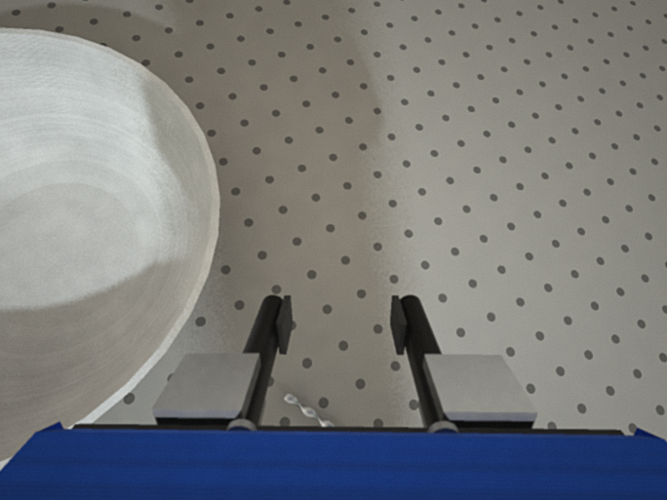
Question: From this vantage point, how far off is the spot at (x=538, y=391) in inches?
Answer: Roughly 7.1 inches.

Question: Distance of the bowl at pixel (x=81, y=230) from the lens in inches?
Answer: Roughly 6.9 inches.

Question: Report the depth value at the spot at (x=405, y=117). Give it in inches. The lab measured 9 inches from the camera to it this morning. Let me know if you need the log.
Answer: 9 inches.

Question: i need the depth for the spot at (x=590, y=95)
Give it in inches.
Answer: Roughly 9.9 inches.

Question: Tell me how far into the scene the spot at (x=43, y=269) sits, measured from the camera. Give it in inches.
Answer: Roughly 6.8 inches.

